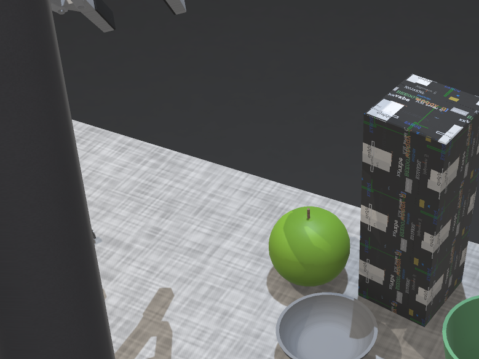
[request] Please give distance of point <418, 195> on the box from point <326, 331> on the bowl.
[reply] About 15.9 cm.
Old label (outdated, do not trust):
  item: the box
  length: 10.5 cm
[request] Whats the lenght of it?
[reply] About 21.1 cm.
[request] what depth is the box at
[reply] About 62.9 cm.
